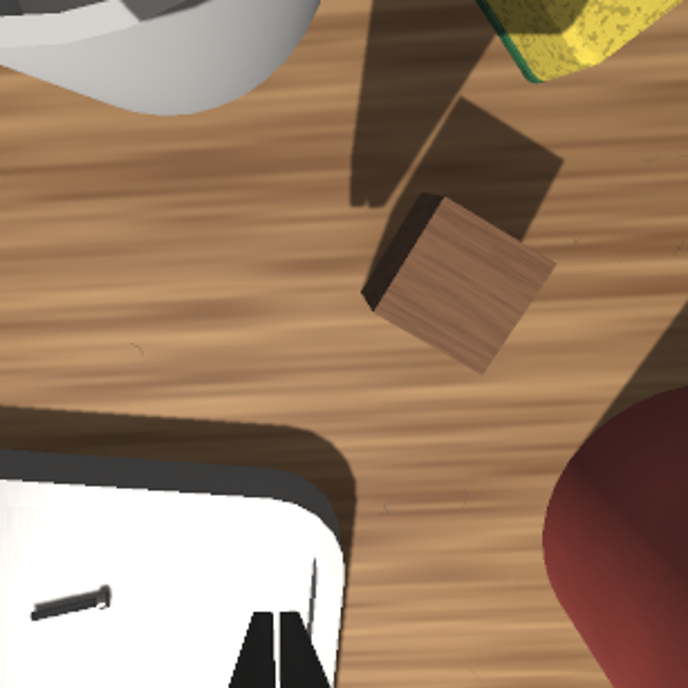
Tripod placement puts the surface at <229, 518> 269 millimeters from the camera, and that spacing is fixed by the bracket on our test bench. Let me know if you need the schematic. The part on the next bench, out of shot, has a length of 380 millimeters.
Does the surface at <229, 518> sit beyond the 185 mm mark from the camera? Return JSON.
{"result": true}
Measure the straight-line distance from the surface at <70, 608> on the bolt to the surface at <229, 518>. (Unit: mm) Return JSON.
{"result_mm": 85}
